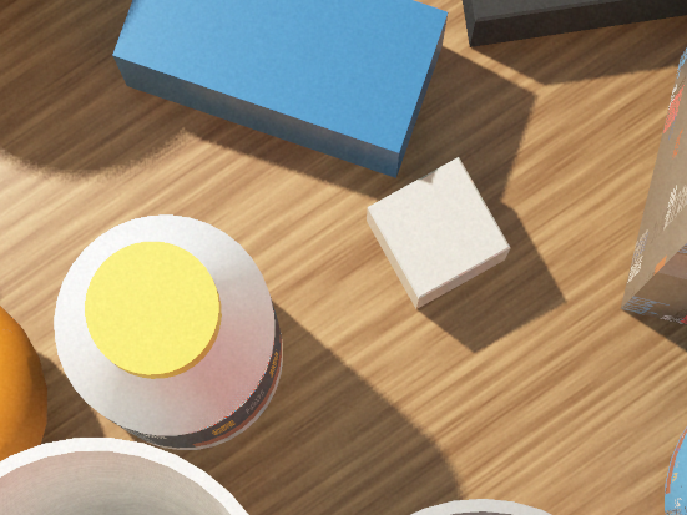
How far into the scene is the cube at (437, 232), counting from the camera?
67.6 cm
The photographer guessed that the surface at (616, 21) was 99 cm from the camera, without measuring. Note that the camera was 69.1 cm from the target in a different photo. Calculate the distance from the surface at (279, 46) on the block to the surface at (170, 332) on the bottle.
11.6 cm
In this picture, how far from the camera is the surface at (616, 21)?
70.4 cm
